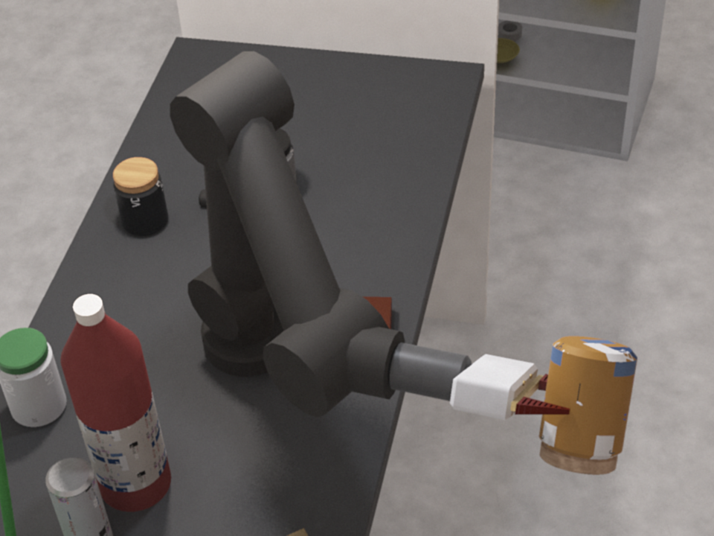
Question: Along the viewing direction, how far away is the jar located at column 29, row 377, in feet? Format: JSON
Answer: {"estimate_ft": 5.3}

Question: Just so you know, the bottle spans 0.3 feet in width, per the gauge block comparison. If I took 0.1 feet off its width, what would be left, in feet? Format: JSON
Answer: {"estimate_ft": 0.2}

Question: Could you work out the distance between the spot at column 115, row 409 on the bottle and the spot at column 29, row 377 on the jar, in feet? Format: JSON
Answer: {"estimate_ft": 0.7}

